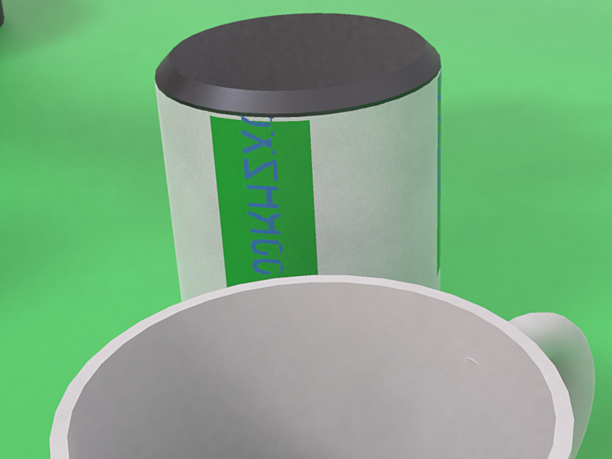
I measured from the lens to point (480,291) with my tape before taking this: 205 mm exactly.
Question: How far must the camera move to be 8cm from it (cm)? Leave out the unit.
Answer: 12.5

